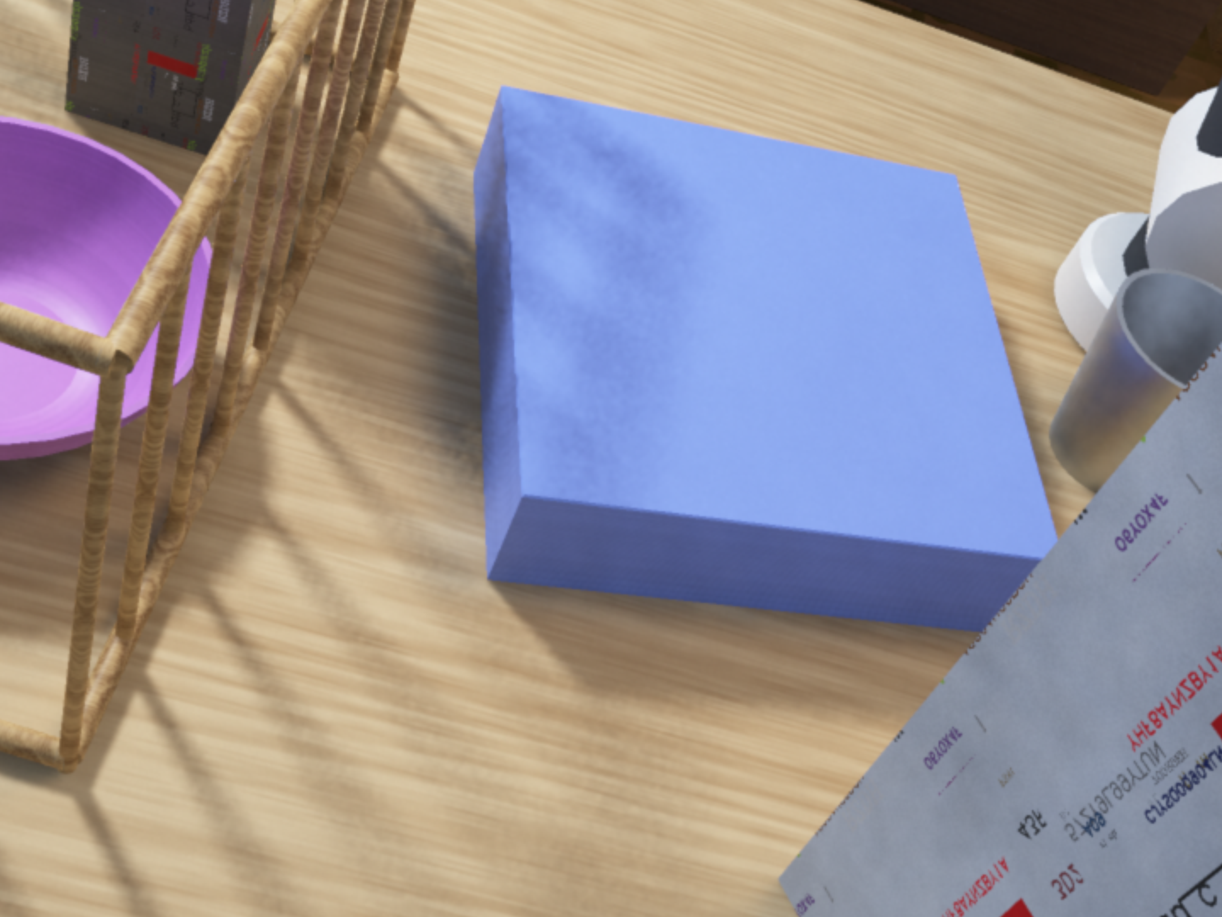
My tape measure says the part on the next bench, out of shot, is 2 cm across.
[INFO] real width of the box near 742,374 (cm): 23
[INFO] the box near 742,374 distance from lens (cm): 70
